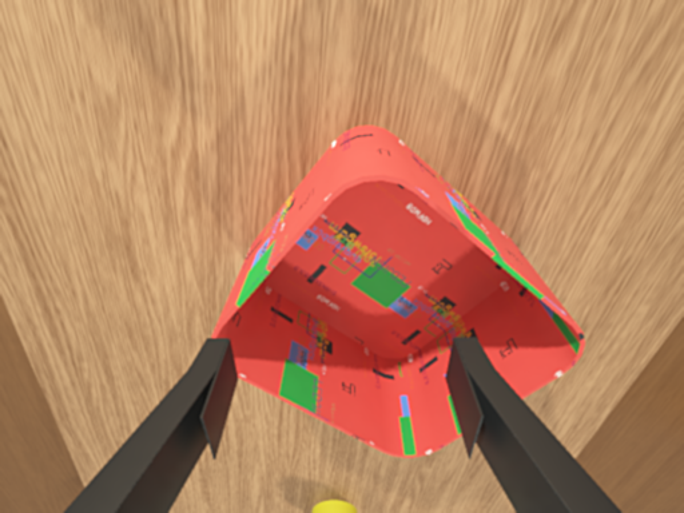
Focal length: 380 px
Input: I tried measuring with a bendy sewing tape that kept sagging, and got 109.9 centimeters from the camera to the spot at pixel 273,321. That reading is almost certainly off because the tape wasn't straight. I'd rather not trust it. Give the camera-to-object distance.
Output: Approximately 25.8 centimeters.
